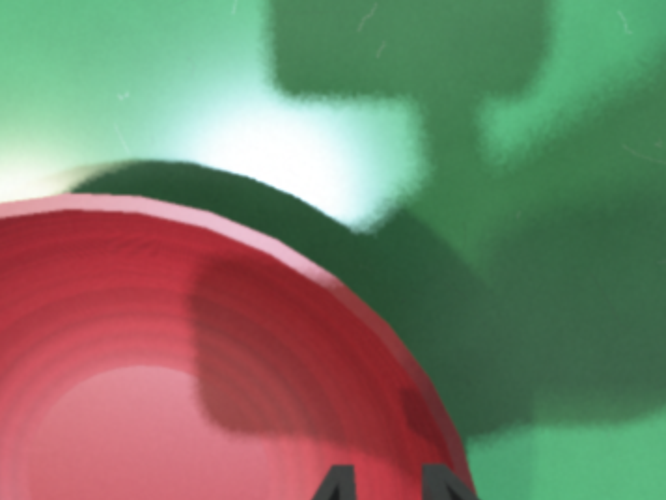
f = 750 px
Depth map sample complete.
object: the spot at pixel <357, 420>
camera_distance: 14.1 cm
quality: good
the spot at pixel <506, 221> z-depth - 14.6 cm
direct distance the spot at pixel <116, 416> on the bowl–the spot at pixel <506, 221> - 8.6 cm
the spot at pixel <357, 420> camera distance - 14.1 cm
